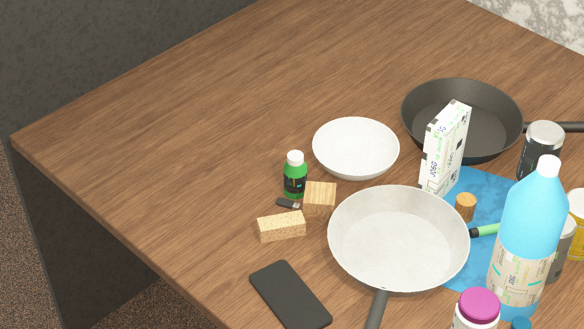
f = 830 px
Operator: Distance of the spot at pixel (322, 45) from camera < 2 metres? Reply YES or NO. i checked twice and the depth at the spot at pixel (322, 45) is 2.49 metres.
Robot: NO.
